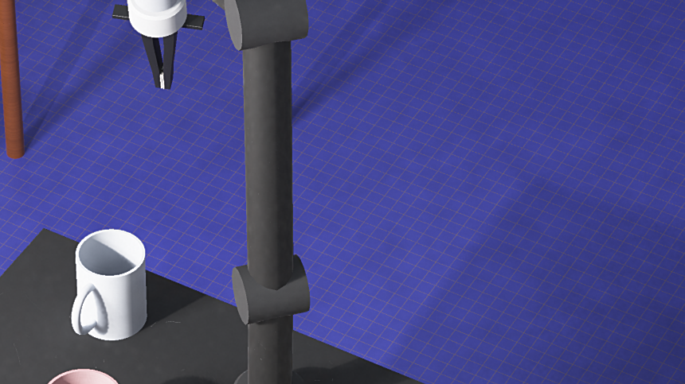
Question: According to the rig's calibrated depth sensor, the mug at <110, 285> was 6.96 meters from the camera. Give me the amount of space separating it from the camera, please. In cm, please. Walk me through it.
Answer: Distance = 696.0 cm, as given
Answer: 696.0 cm
